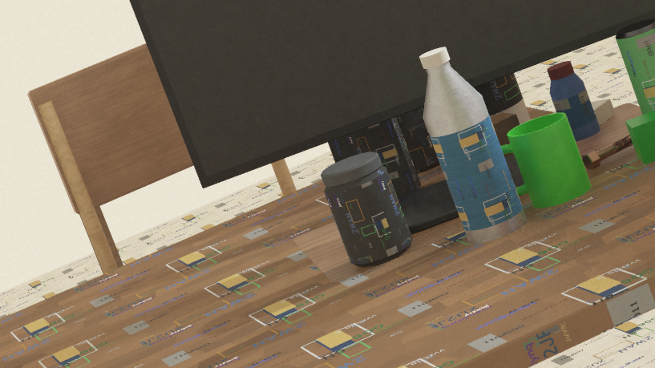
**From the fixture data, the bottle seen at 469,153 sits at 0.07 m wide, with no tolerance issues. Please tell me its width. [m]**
0.07

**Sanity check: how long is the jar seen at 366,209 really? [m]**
0.13

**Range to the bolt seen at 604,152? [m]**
2.78

